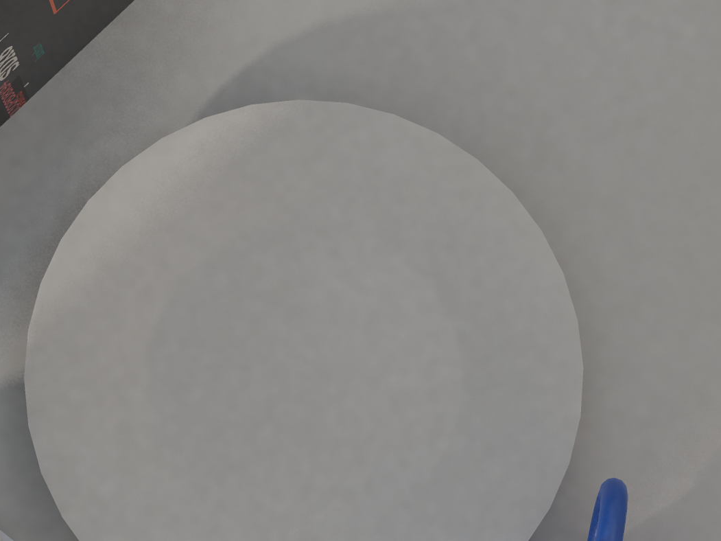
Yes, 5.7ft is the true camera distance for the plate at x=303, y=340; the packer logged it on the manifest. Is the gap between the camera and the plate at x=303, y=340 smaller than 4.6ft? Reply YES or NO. NO
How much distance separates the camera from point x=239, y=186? approx. 5.7ft
